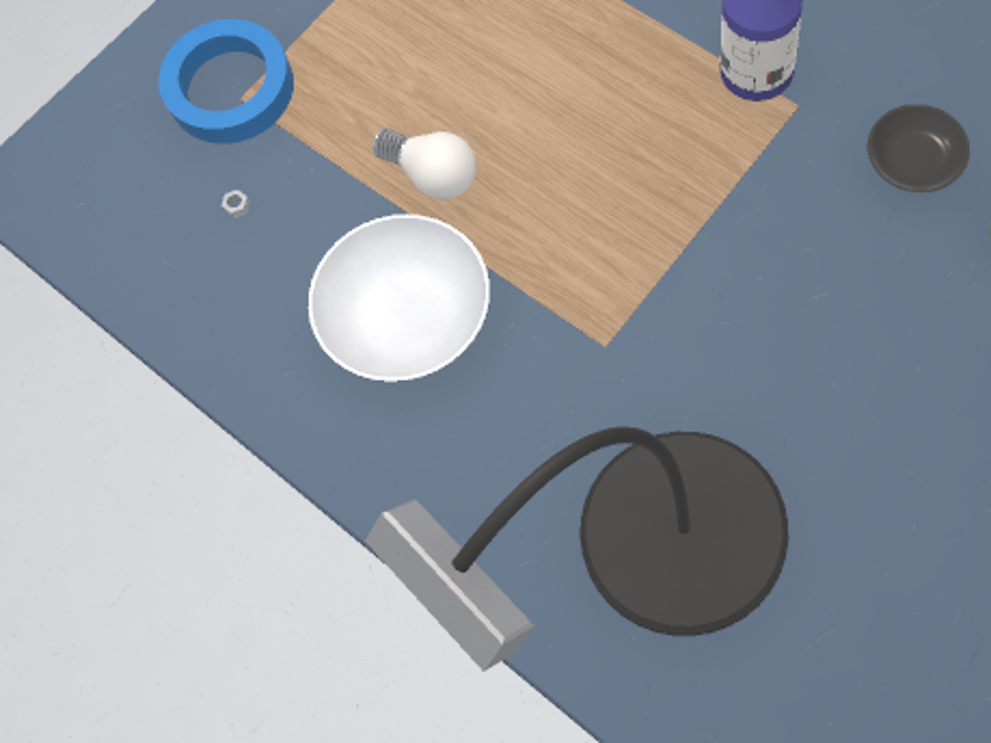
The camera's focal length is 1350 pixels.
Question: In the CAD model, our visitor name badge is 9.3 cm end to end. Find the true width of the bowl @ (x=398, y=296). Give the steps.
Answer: Distance ~ 106.7 cm
Edge pixels: (309, 296), (489, 296)
Size in pixels = 489 - 309 = 180 px
Physical size = distance * size in pixels / focal length = 106.7 * 180 / 1350 = 14.2 cm
